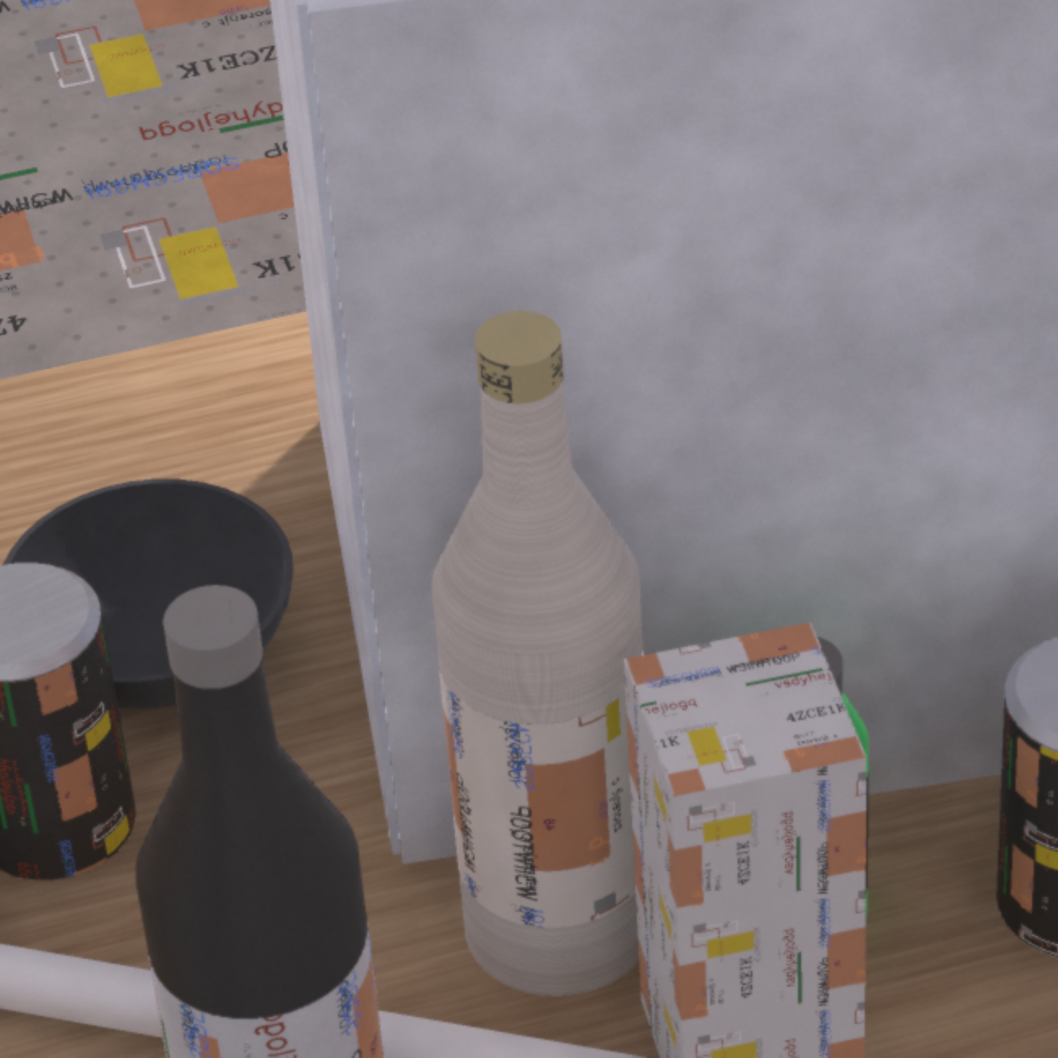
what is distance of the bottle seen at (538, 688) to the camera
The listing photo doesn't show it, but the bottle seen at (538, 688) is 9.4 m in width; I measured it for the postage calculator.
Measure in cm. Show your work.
9.4 m can't be right, so I'll go by the picture.
Actual size ≈ 7.5 cm
Edge pixels: (439, 658), (643, 648)
Size in pixels = √((643 − 439)² + (658 − 648)²) = 204 px
Focal length ≈ 3780 px
Depth = focal length × actual size / size in pixels = 3780 × 7.5 / 204 = 139.0 cm
